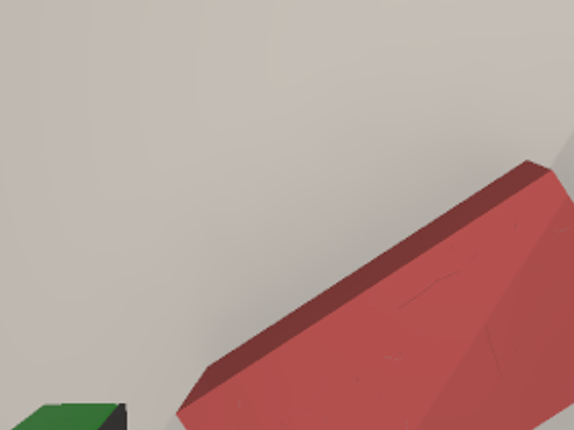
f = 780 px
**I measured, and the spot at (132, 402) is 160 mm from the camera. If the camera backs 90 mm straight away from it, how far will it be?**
250 mm

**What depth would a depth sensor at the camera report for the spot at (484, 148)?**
144 mm

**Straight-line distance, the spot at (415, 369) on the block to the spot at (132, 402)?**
60 mm

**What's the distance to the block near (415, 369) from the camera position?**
129 mm

